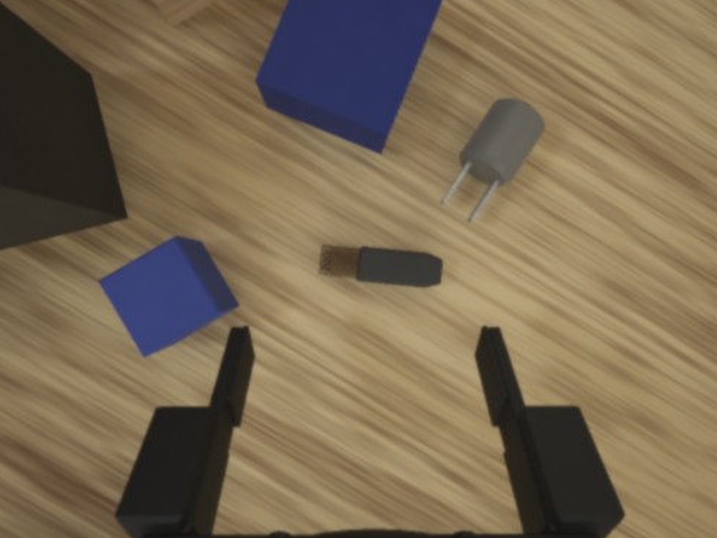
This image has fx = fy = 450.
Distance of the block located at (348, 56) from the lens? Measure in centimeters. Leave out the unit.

15.9

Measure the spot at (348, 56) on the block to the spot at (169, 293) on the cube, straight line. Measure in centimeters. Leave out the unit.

10.3

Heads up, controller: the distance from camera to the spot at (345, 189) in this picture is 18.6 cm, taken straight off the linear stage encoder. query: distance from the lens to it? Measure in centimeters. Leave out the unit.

18.6

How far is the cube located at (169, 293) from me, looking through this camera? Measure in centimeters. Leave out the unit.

15.3

